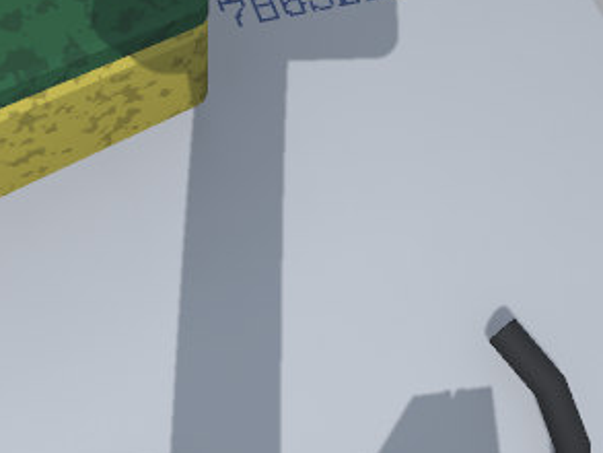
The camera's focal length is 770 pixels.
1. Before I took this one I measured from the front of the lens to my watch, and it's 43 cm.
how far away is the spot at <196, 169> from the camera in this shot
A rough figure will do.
14 cm
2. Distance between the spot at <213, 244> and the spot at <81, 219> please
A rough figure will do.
2 cm
